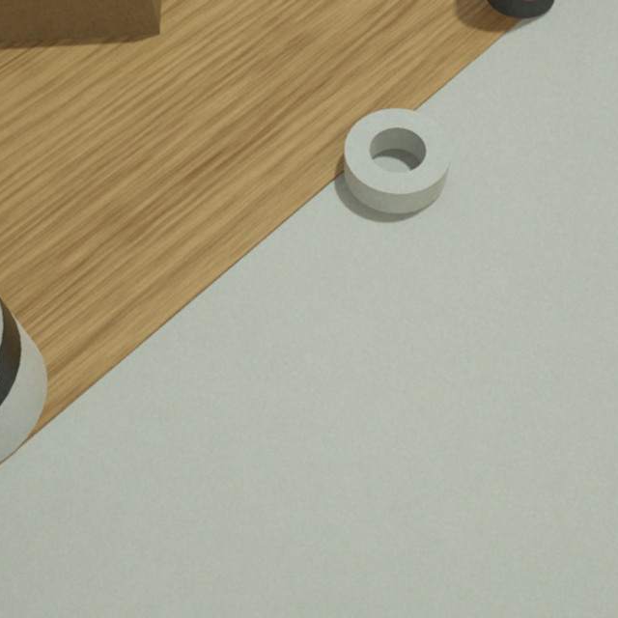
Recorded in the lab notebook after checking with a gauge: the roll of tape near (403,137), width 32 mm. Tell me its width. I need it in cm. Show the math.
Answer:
Physical size ≈ 3.2 cm, as given
So the width is 3.2 cm.
